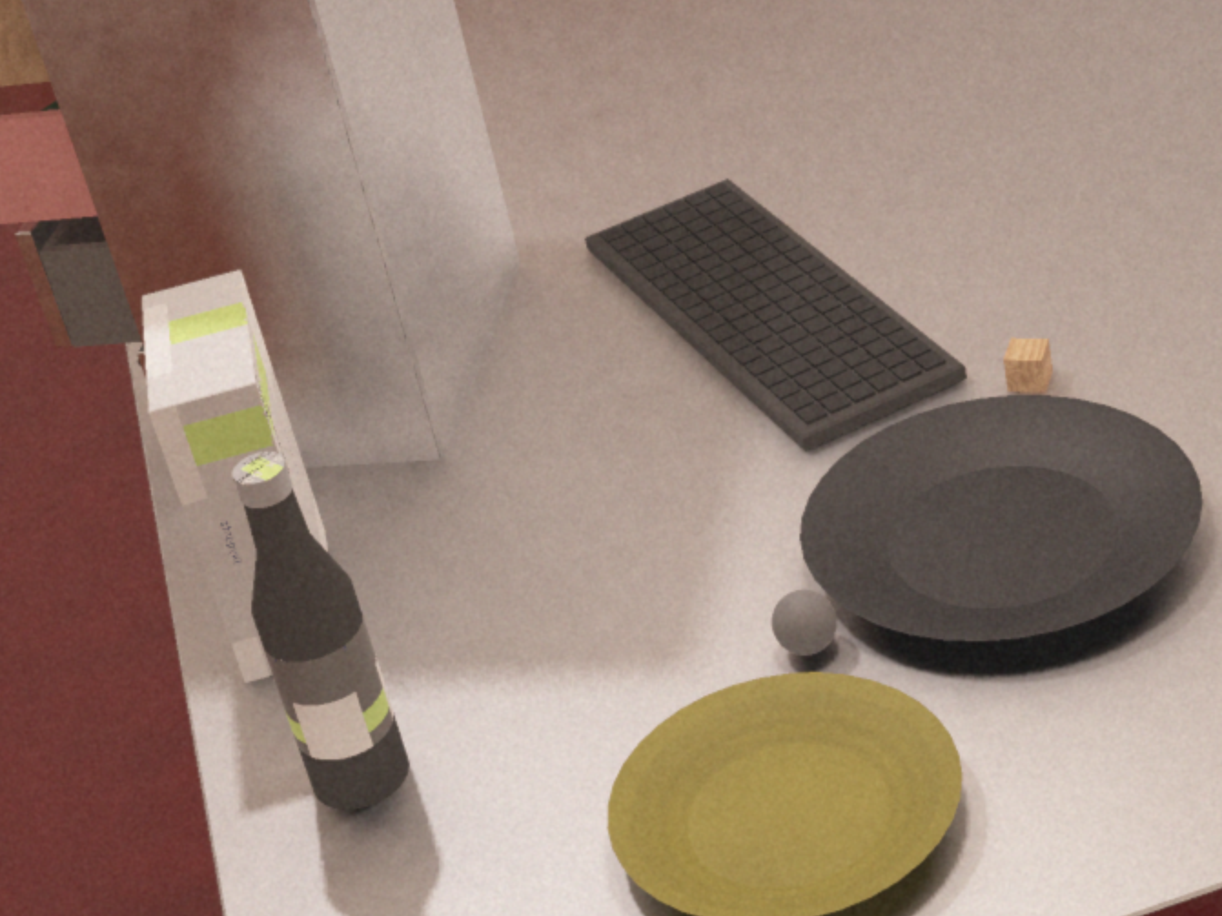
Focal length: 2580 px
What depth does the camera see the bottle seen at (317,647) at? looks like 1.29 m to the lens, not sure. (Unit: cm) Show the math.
Physical span ≈ 5.9 cm
Opposite edges: (262, 646), (361, 613)
Apparent span = √((361 − 262)² + (646 − 613)²) = 104 px
Depth = focal length × physical span / apparent span = 2580 × 5.9 / 104 = 146.4 cm
